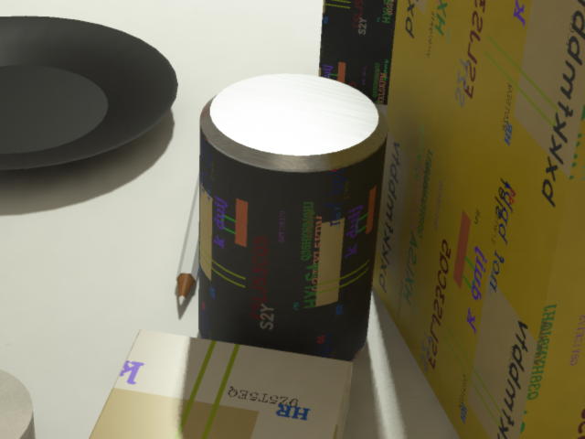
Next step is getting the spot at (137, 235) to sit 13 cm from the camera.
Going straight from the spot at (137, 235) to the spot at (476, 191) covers 21 cm.
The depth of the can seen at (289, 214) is 48 cm.
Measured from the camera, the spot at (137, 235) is 62 cm away.
